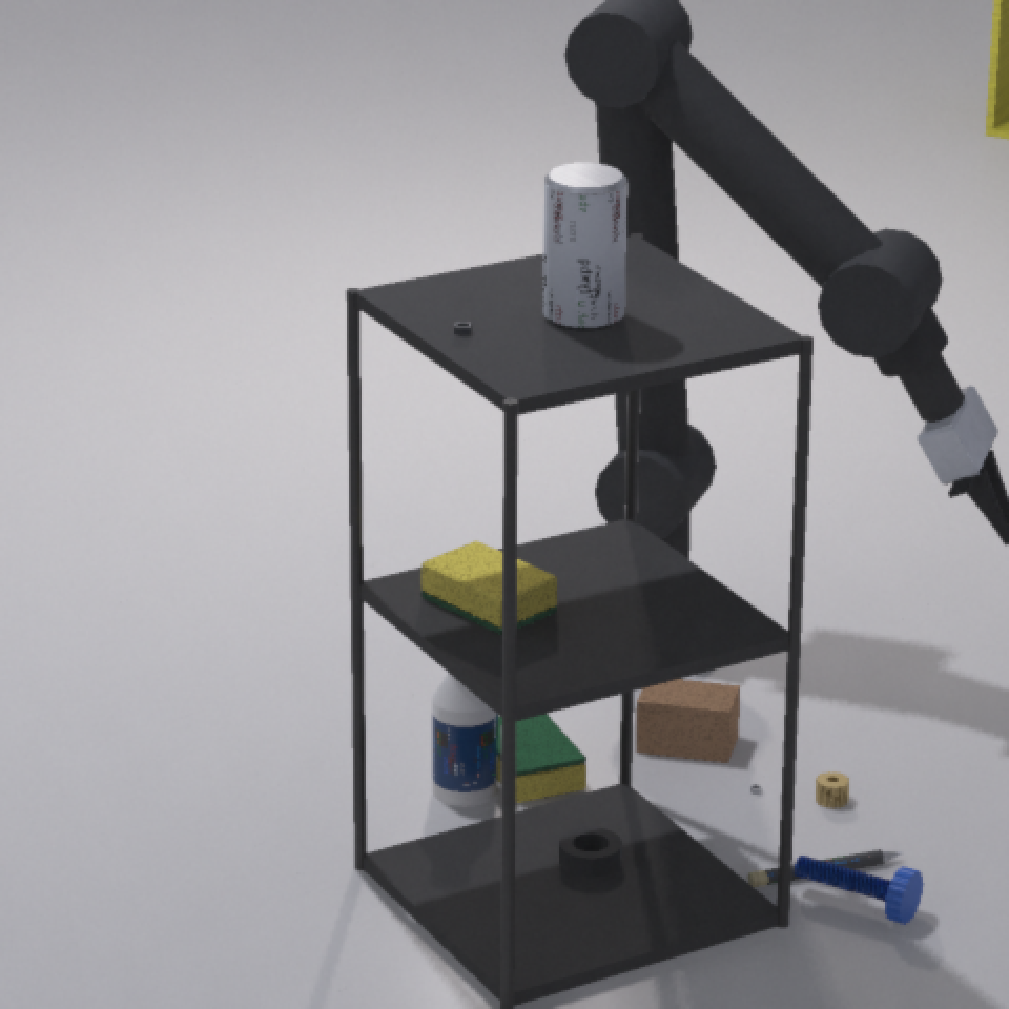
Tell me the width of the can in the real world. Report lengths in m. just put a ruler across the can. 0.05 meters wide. 0.05 m
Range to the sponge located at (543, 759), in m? 2.7 m
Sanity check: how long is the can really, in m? 0.1 m
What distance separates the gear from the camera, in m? 2.69 m
